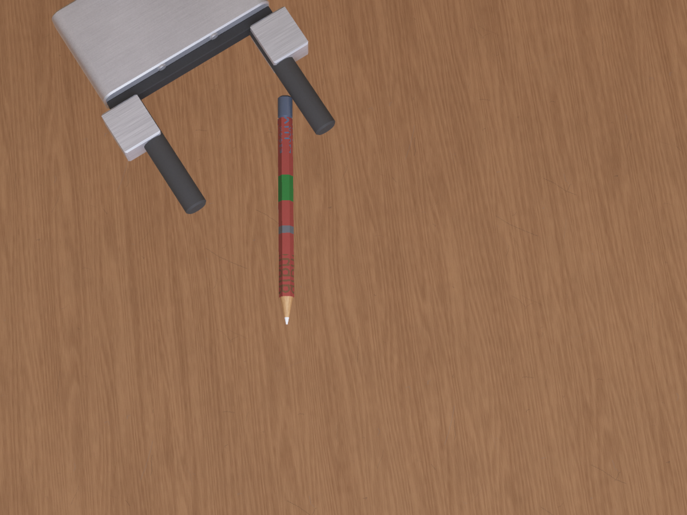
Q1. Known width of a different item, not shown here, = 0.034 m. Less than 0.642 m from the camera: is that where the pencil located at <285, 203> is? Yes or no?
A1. No.

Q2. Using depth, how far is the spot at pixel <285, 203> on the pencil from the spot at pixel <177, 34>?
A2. 0.113 m.

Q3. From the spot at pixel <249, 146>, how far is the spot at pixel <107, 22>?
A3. 1.052 m.

